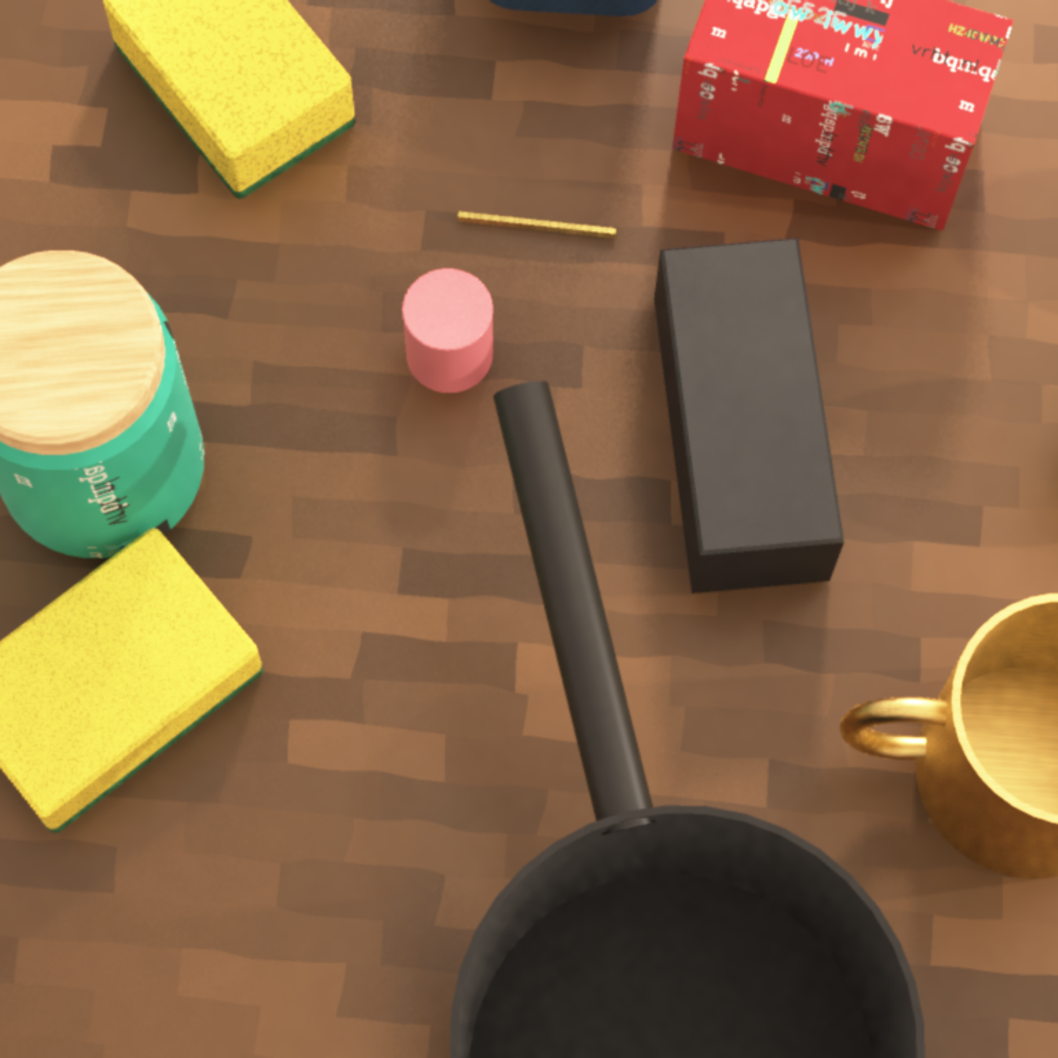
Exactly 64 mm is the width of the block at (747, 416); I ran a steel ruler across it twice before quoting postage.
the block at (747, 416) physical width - 64 mm
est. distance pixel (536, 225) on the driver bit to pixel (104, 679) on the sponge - 280 mm
